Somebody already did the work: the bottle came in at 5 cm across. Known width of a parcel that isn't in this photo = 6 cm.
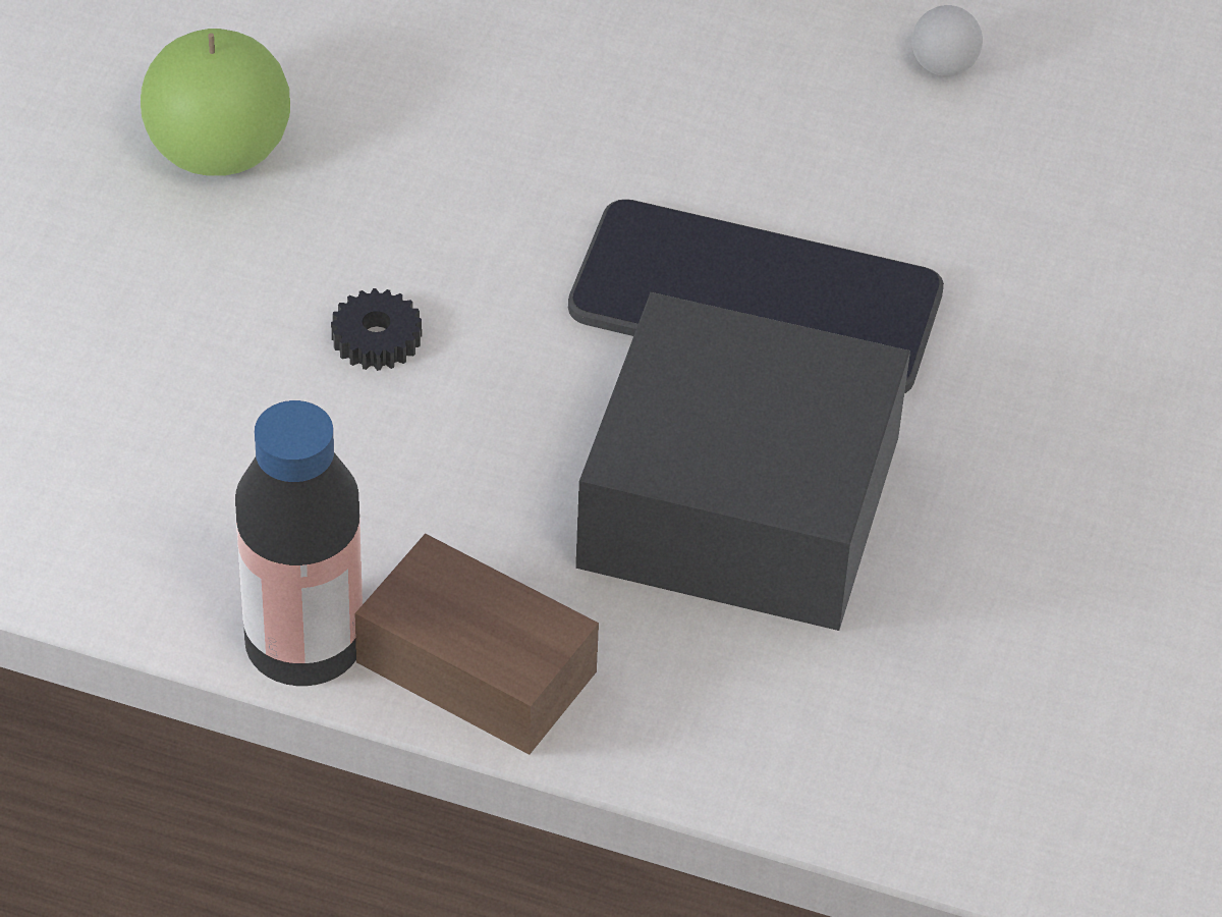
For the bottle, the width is 5 cm.
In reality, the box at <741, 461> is 13 cm wide.
